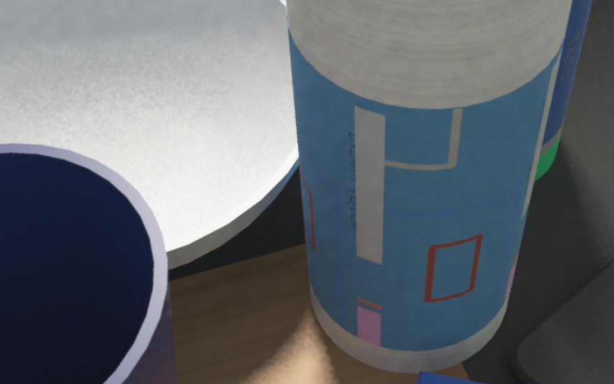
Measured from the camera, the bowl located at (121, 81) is 40 cm away.
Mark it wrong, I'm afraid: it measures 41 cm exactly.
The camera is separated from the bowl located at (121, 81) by 41 cm.
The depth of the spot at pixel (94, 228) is 26 cm.
